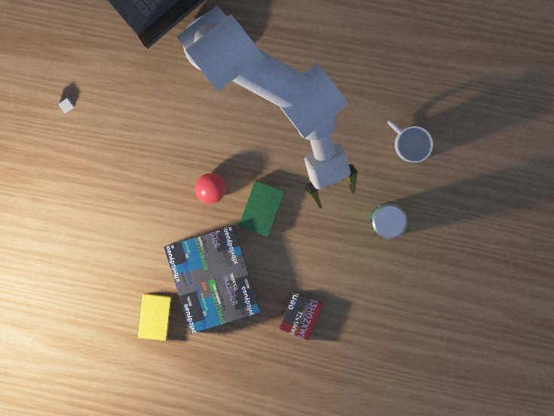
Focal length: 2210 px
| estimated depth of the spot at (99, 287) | 4.81 m |
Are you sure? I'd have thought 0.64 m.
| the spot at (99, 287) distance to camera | 4.81 m |
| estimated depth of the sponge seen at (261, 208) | 4.78 m |
